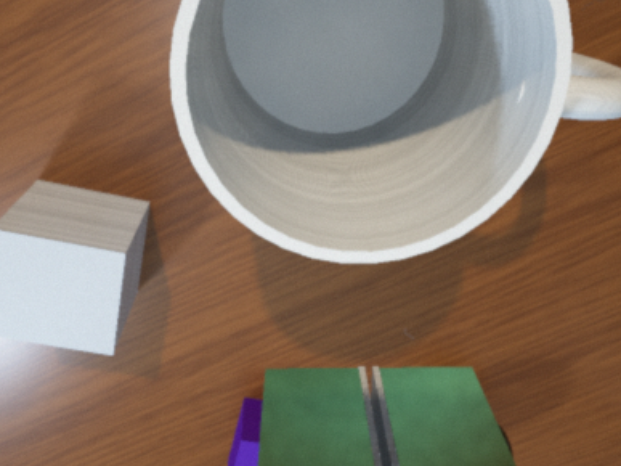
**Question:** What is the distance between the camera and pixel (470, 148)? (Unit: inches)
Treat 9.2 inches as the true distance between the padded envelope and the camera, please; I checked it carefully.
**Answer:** approximately 6.2 inches

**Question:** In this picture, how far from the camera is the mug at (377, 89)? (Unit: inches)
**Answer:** approximately 8.5 inches

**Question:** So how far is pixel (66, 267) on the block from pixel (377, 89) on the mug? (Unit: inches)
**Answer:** approximately 4.9 inches

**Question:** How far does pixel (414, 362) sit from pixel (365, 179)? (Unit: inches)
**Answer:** approximately 5.1 inches

